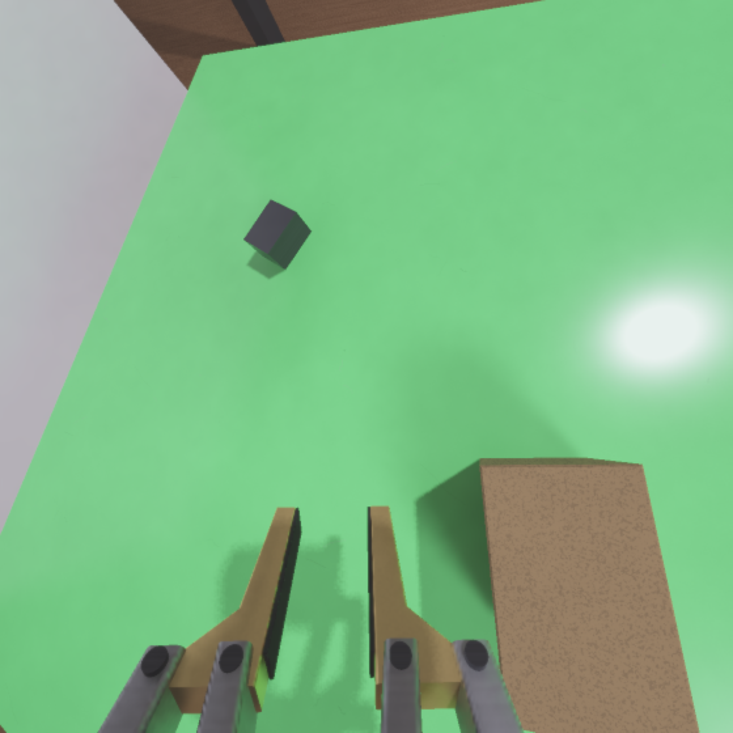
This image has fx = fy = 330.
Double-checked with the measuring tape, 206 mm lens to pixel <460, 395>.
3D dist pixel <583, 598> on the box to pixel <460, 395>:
114 mm
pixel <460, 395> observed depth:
206 mm
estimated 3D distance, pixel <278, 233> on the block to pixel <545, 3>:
265 mm
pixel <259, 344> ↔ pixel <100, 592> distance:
231 mm
